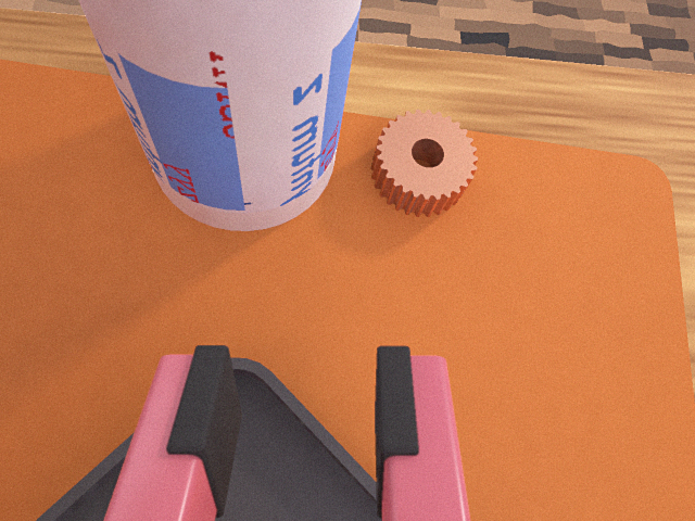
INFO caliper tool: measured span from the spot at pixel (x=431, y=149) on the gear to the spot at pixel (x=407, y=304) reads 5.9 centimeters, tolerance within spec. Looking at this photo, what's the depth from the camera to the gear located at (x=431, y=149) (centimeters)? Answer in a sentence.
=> The distance between the lens and the gear located at (x=431, y=149) is 21.5 centimeters.
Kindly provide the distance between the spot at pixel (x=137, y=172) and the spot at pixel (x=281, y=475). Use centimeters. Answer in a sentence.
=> The spot at pixel (x=137, y=172) and the spot at pixel (x=281, y=475) are 11.7 centimeters apart.
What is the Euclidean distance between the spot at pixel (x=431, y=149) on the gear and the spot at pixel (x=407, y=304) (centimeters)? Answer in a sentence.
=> The Euclidean distance from the spot at pixel (x=431, y=149) on the gear to the spot at pixel (x=407, y=304) measures 5.9 centimeters.
